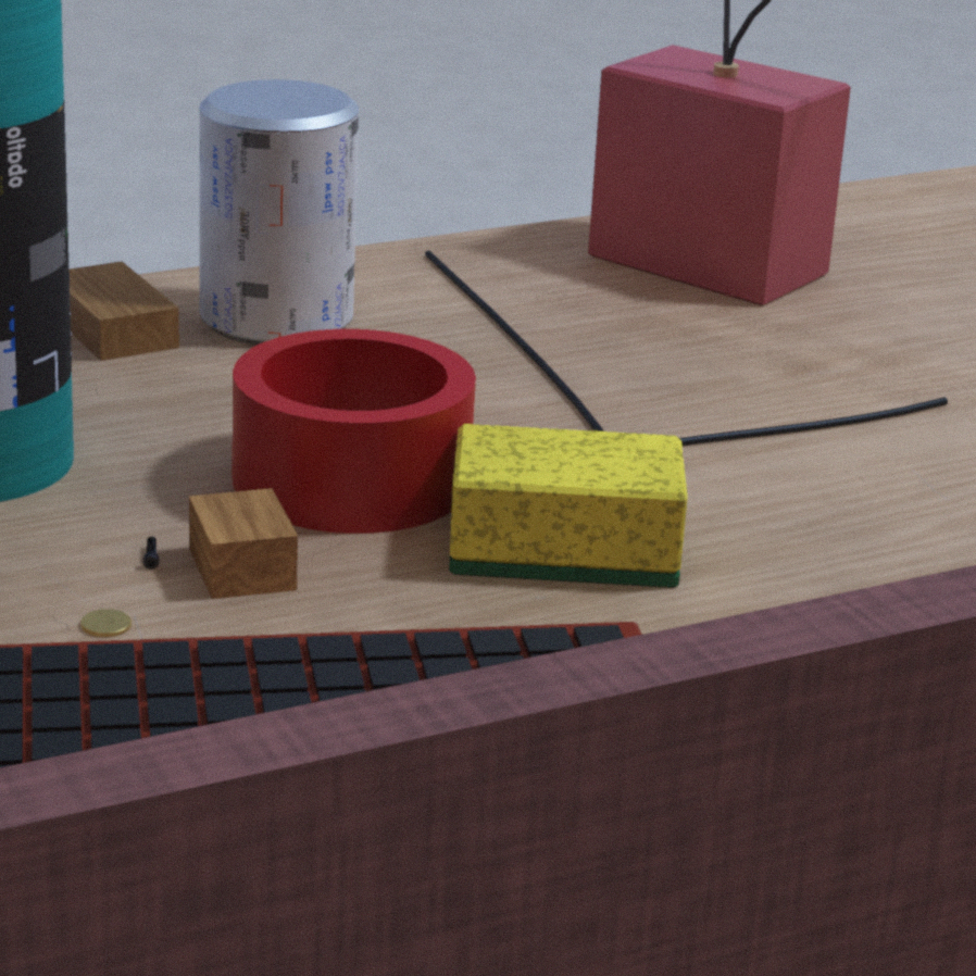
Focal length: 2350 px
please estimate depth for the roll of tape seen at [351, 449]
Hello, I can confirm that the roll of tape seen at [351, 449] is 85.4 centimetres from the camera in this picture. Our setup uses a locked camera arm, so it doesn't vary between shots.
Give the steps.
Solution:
Distance ≈ 85.4 cm (given)
Answer: 85.4 cm
